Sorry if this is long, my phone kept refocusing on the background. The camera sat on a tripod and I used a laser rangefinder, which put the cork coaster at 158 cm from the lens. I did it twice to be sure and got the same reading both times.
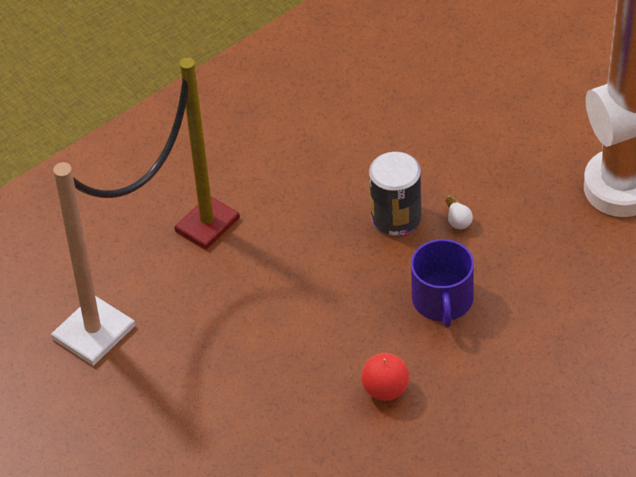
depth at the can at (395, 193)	347 cm
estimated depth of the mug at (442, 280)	348 cm
